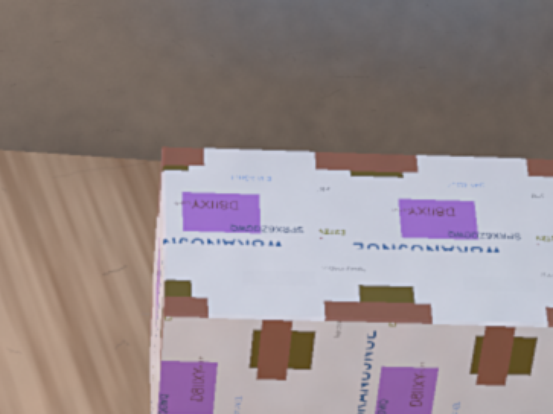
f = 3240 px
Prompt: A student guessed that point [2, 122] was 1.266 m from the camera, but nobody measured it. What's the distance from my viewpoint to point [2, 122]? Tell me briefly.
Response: It's 1.013 m away.

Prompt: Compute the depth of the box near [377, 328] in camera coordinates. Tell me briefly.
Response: The box near [377, 328] sits about 0.875 m away.

